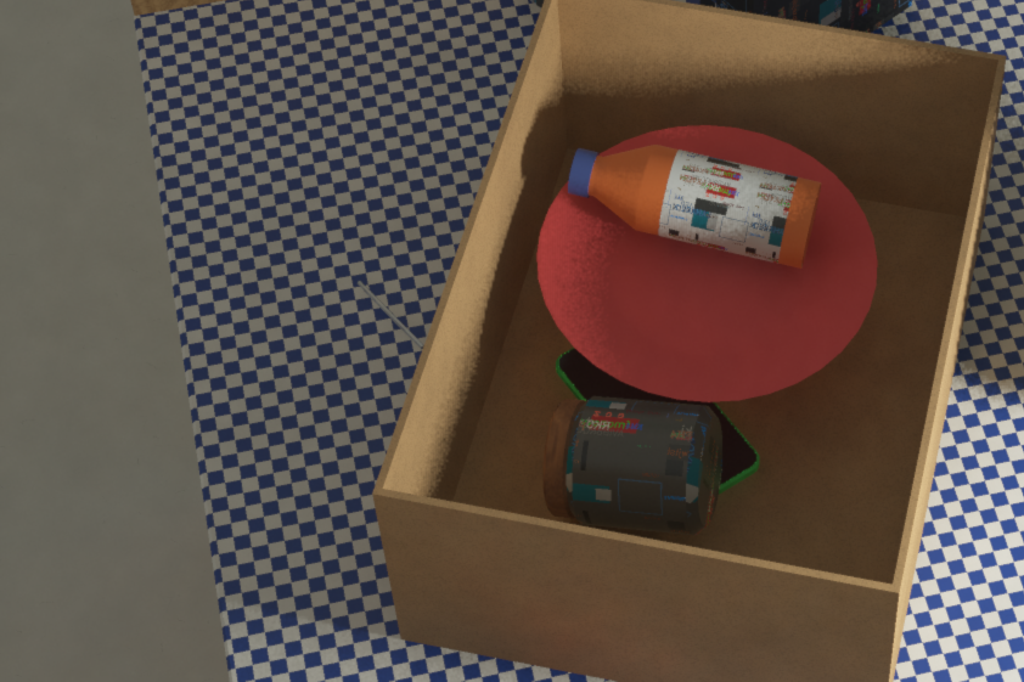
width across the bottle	0.05 m
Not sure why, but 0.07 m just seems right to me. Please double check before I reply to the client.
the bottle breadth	0.05 m
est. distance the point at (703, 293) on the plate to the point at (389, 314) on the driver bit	0.22 m
